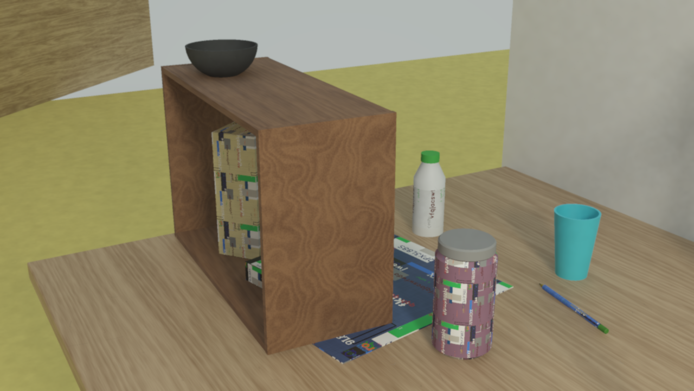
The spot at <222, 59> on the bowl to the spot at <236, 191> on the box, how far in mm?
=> ~194mm.
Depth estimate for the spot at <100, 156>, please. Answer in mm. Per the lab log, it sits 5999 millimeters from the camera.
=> 5999mm.
